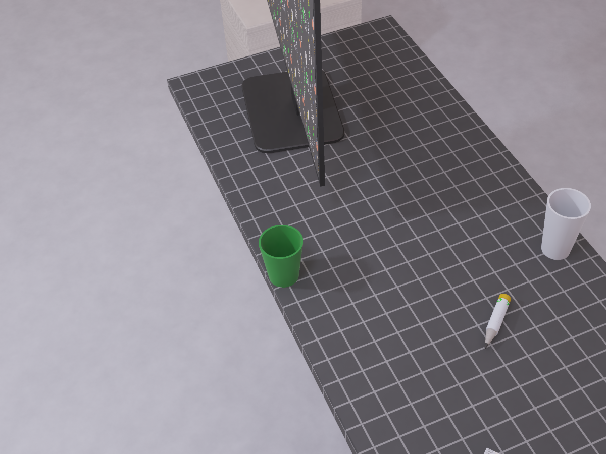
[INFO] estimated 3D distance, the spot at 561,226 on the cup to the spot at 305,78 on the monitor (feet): 1.5
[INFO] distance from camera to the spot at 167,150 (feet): 8.3
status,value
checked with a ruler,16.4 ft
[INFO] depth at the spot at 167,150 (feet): 16.4
